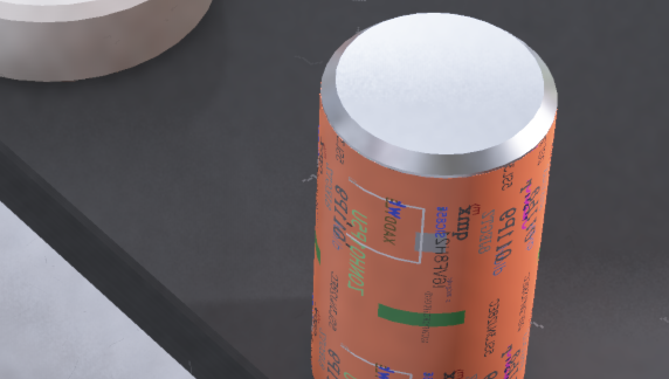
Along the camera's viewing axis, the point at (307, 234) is 84.2 cm out.
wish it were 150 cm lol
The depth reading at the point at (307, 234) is 84.2 cm.
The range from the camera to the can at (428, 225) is 70.9 cm.
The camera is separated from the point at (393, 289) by 73 cm.
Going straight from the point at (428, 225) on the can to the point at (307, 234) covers 13.8 cm.
